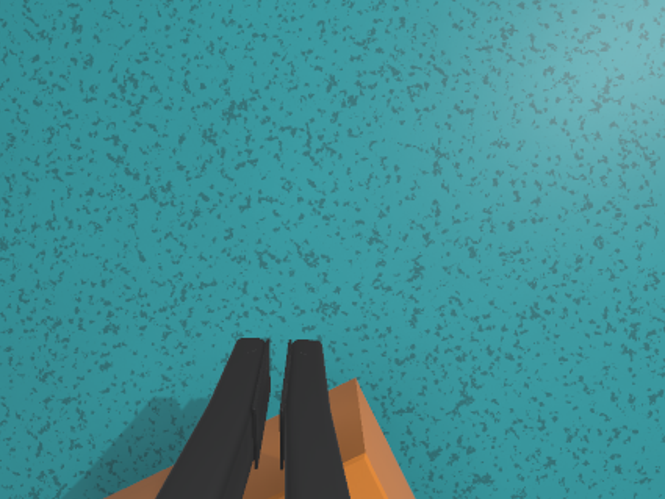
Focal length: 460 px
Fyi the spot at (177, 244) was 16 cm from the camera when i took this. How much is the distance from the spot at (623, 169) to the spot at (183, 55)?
About 15.4 cm.
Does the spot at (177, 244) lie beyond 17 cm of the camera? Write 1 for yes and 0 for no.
0
